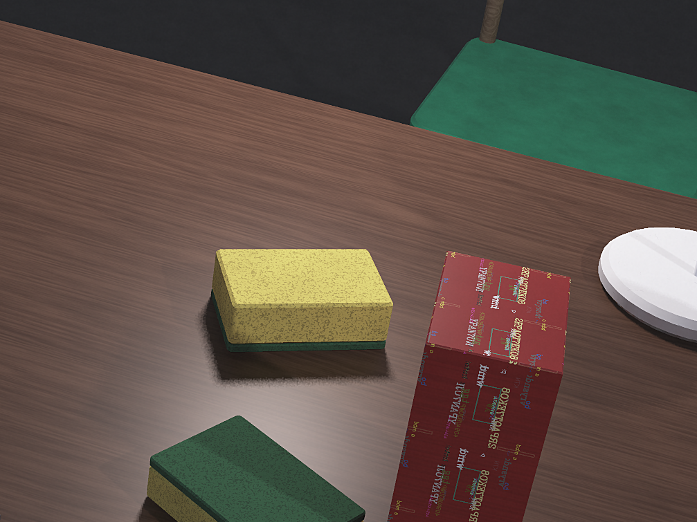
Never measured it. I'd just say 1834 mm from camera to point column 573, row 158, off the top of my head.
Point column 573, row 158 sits 2195 mm from the camera.
